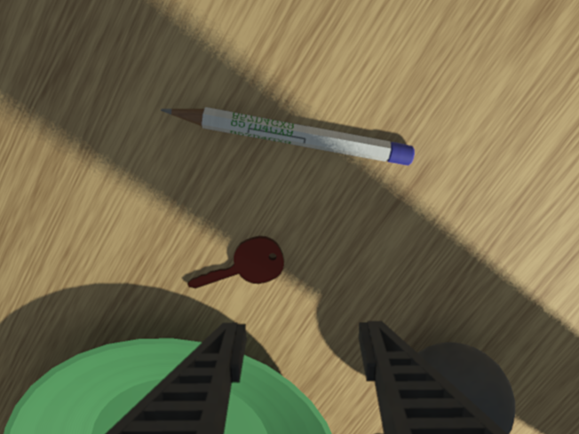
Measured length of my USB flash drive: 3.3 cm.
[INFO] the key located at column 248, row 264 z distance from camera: 25.3 cm.
